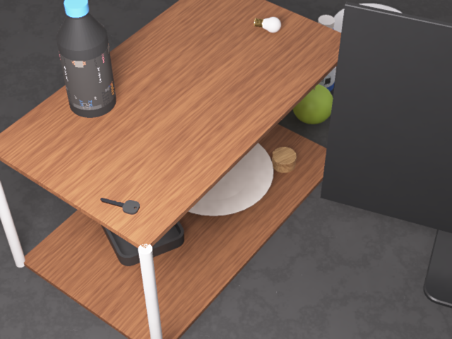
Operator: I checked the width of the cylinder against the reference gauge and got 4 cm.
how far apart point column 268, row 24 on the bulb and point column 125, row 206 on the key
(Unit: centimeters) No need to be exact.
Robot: I get 40 cm.
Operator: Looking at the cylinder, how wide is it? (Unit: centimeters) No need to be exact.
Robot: The stated value is 4 cm.
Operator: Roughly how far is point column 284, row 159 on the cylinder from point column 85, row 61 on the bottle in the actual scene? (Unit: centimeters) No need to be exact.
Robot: Straight line: 46 cm.
